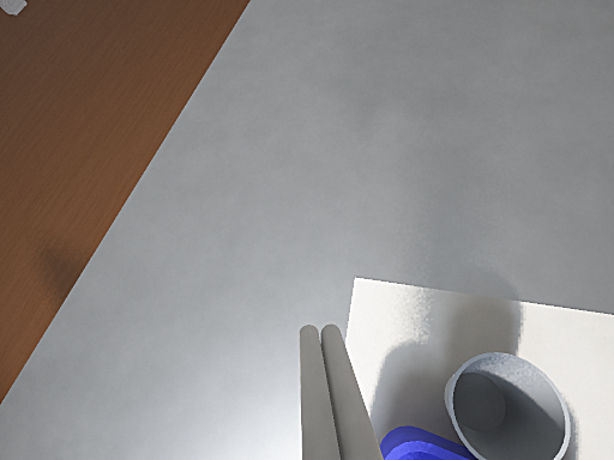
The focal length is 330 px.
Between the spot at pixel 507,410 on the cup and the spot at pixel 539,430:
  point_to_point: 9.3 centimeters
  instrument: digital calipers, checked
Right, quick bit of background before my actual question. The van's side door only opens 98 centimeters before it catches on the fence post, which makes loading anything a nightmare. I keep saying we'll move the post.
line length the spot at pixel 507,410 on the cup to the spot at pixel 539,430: 9.3 centimeters.
